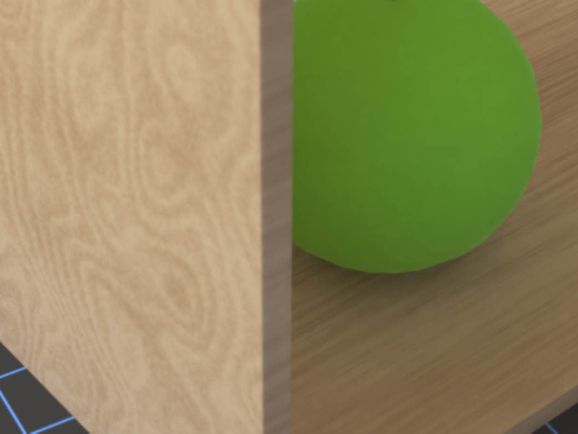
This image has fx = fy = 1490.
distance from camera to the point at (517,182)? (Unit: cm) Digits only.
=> 35.8
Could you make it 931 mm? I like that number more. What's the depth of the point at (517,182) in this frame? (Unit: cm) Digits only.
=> 35.8
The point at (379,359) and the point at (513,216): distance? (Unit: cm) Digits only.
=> 6.9
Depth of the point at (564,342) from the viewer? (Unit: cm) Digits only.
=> 36.5
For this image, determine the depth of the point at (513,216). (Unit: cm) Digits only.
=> 40.4
